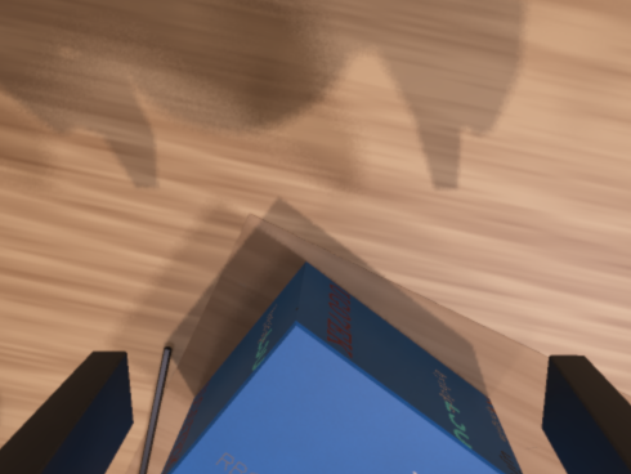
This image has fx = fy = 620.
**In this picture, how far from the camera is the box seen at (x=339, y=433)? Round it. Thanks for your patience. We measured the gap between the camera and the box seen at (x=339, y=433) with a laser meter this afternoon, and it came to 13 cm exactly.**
13 cm

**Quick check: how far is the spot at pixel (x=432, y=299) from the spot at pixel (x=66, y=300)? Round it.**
10 cm

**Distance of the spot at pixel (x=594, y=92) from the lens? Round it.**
15 cm

